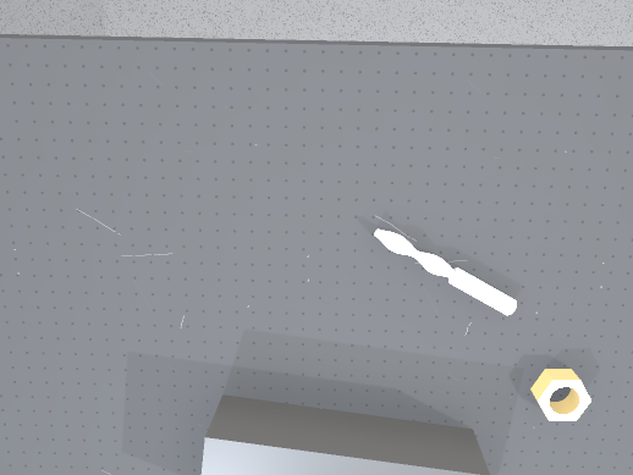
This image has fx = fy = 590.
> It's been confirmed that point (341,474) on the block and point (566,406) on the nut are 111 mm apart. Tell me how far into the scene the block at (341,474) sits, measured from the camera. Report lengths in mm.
251 mm.
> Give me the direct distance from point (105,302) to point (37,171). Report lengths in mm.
65 mm
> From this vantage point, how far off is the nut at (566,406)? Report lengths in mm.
272 mm.
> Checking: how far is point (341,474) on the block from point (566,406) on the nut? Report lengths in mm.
It's 111 mm.
